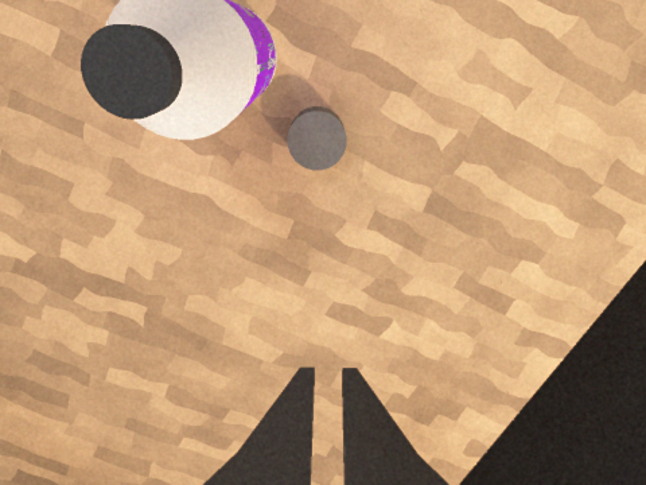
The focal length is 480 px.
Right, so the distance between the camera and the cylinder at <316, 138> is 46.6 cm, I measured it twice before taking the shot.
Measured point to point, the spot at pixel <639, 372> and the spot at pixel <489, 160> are 57 cm apart.
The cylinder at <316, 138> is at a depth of 46.6 cm.
